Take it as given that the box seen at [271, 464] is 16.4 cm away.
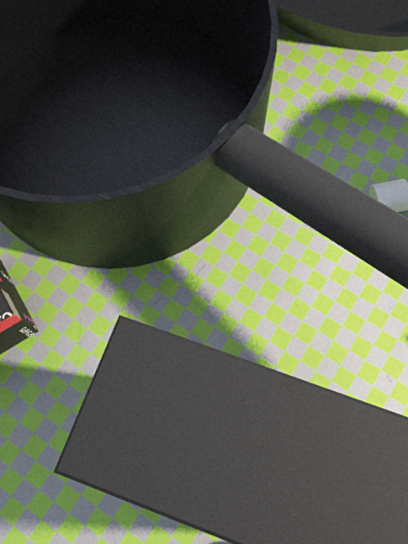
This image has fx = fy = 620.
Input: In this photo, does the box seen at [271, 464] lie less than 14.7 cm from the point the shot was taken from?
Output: Nope.
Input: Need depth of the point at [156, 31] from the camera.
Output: 42.8 cm from the camera.
